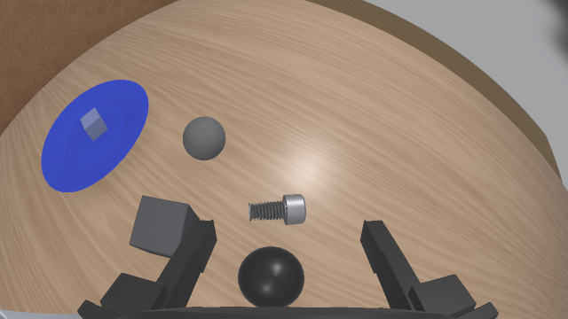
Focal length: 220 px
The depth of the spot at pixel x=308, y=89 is 34.8 cm.
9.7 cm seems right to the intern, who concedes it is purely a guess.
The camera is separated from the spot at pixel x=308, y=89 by 34.8 cm.
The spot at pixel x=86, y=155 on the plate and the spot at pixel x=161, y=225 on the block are 19.6 cm apart.
